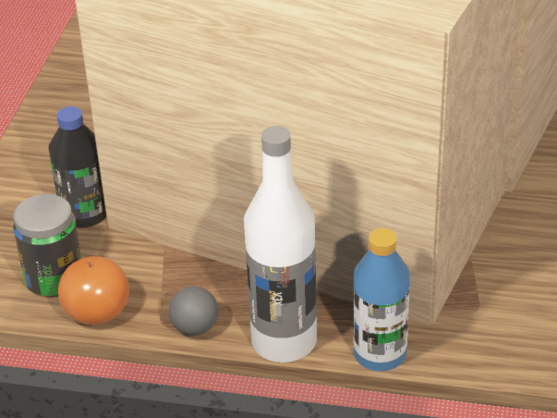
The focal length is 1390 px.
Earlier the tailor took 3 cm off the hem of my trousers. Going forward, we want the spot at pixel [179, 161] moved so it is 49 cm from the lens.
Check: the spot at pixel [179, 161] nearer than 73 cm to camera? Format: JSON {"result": false}
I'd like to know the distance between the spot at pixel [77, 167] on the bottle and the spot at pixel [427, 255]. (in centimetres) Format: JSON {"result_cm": 45}
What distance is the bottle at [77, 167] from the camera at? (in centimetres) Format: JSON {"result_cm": 172}
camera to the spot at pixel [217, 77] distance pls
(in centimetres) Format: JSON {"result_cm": 153}
